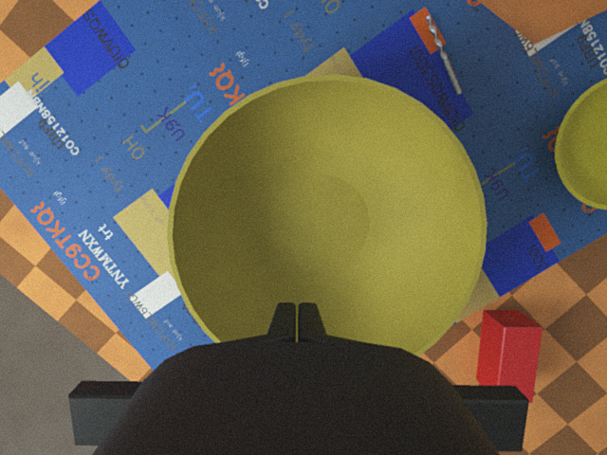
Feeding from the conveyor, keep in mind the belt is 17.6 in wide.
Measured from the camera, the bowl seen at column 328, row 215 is 10.5 in away.
